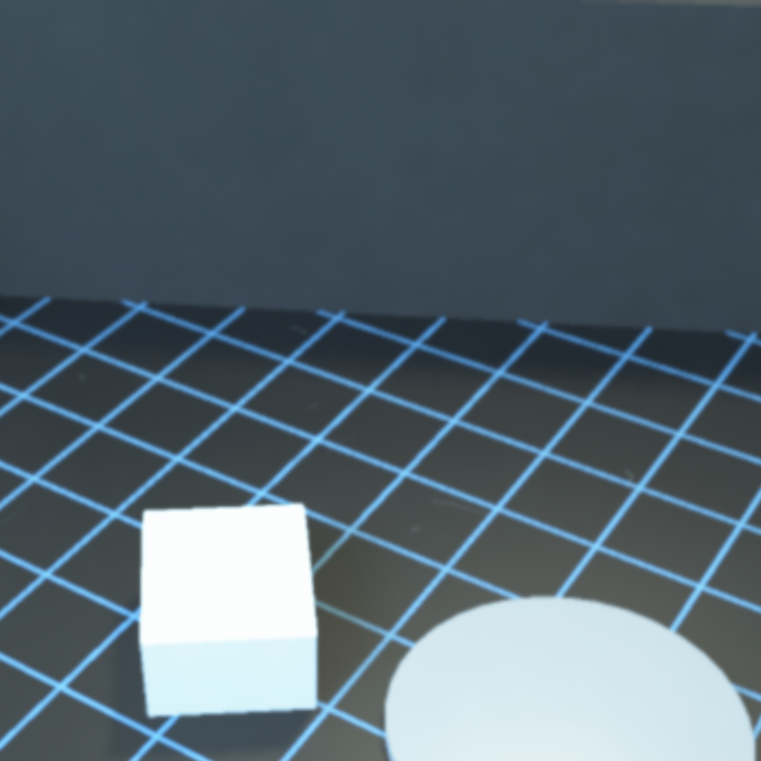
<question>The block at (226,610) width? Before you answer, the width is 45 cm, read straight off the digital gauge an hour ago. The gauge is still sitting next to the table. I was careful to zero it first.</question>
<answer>That 45 cm doesn't fit this picture. I'd estimate 45 mm.</answer>
